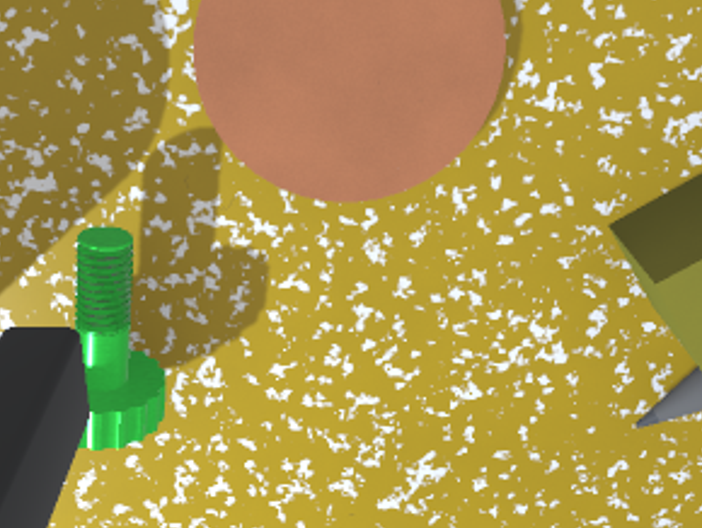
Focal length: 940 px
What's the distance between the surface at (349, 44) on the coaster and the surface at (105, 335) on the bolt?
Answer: 10.6 cm
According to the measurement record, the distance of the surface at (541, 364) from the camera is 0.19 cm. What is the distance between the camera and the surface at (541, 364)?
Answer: It looks closer to 30.8 cm, so I'd double-check that 0.19 cm.
